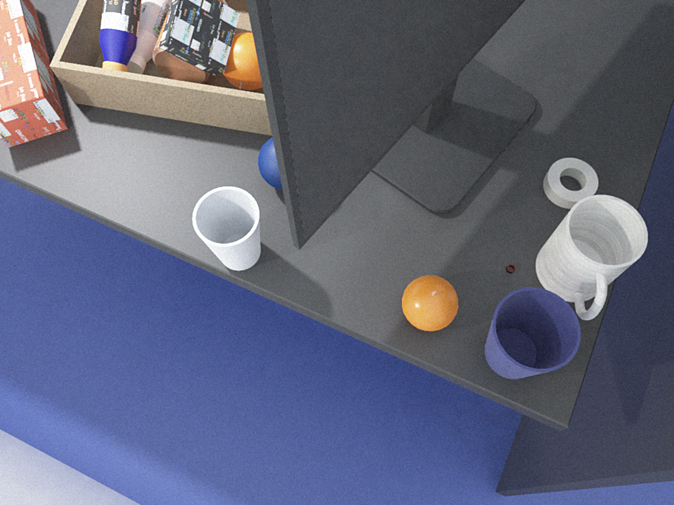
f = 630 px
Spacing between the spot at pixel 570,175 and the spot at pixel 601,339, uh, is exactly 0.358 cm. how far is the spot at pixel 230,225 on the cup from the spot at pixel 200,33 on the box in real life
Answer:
0.233 meters
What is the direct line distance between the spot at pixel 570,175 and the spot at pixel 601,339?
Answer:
About 0.358 meters, going by the photo. Is 0.358 cm a typo?
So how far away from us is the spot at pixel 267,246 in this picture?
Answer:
0.755 meters
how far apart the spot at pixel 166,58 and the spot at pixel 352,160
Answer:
0.336 meters
